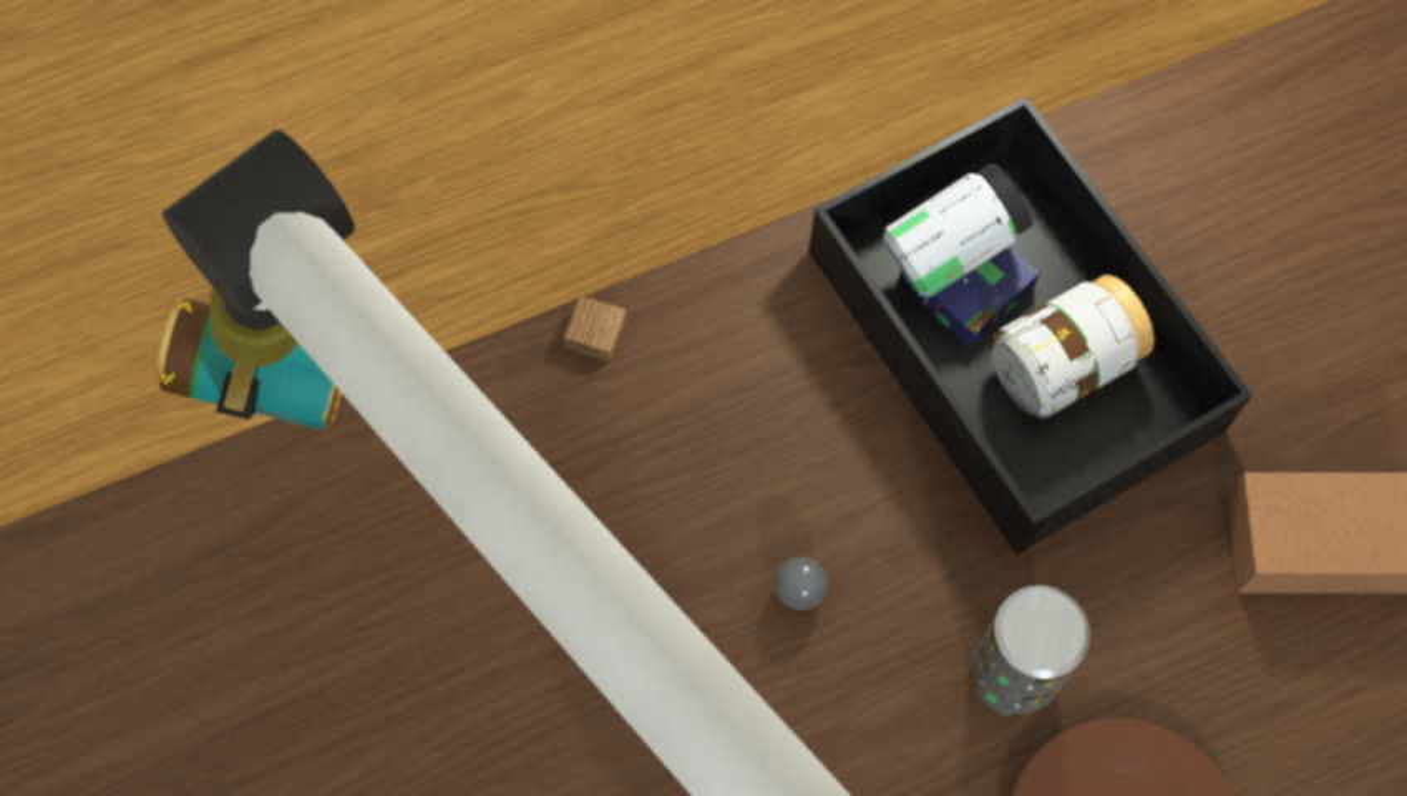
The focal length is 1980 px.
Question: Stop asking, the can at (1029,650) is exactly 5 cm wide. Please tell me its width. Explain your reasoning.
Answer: Actual span = 5.0 cm (your figure)
No estimate is needed, so the answer is 5.0 cm.
